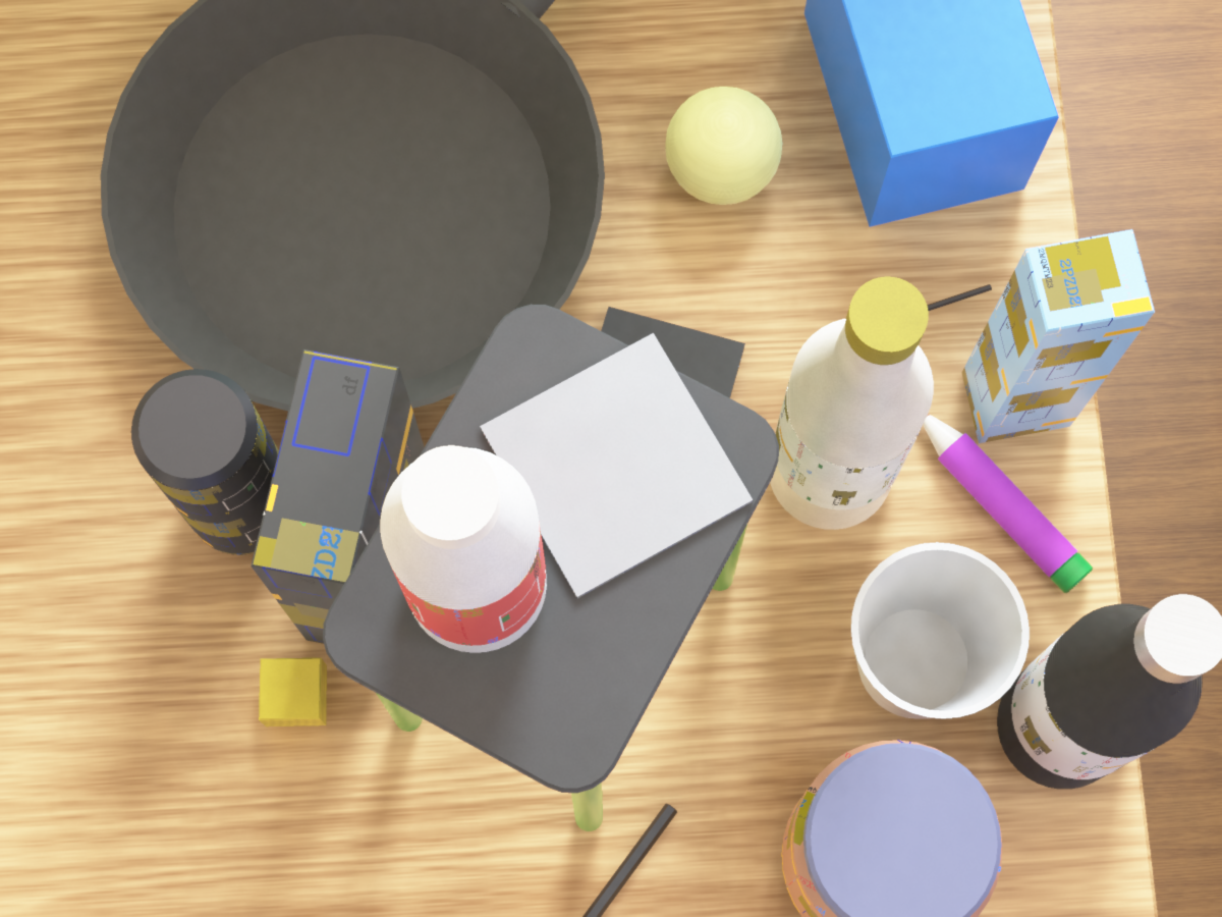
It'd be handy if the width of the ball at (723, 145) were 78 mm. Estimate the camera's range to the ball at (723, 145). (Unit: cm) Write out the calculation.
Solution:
Physical size ≈ 5.6 cm
Opposite edges: (665, 145), (781, 145)
Size in the image = 781 - 665 = 116 px
Focal length ≈ 2210 px
Distance from the camera = focal length · physical size / size in the image = 2210 · 5.6 / 116 = 106.7 cm
